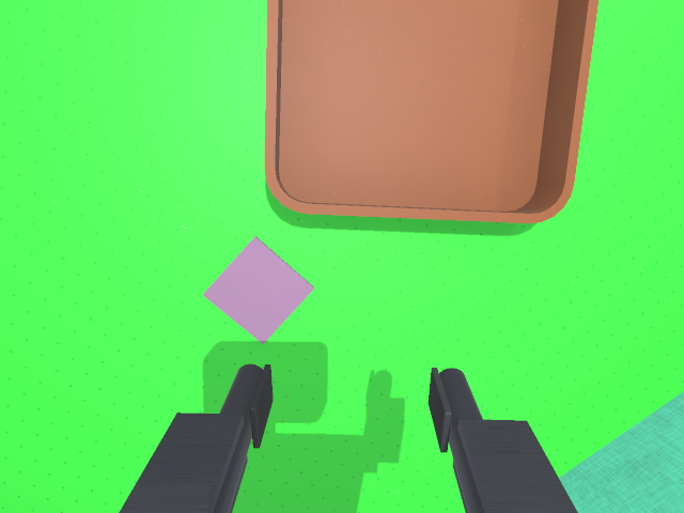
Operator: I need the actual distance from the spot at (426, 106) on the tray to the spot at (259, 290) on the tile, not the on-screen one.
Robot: 6.7 inches
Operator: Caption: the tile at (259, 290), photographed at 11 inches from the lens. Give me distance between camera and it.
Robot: 11 inches
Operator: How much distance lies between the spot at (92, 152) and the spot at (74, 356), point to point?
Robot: 5.5 inches
